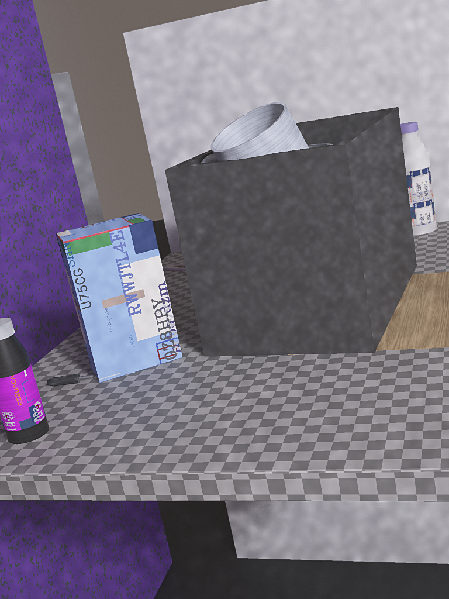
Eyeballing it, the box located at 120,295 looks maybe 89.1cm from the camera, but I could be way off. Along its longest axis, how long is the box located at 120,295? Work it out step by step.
Distance from the camera ≈ 85.4 cm
Edge pixels: (102, 222), (139, 370)
Size in pixels = √((139 - 102)² + (370 - 222)²) = 153 px
Focal length ≈ 740 px
Real size = distance from the camera × size in pixels / focal length = 85.4 × 153 / 740 = 17.7 cm
